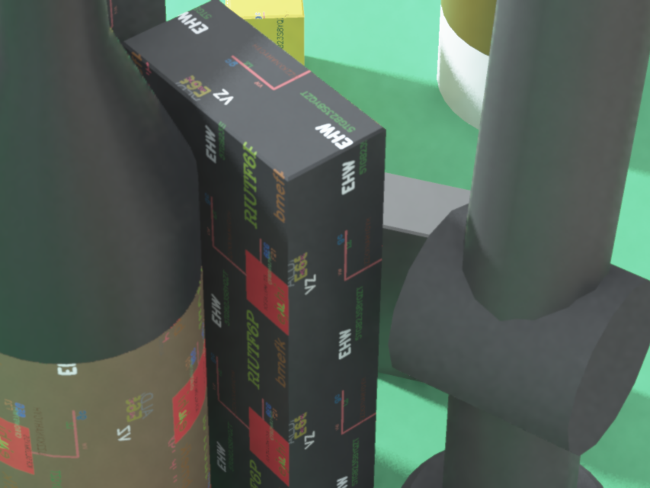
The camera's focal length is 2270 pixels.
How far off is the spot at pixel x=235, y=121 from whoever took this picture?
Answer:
About 66.5 cm.
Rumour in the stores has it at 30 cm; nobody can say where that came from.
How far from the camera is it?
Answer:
About 66.5 cm.
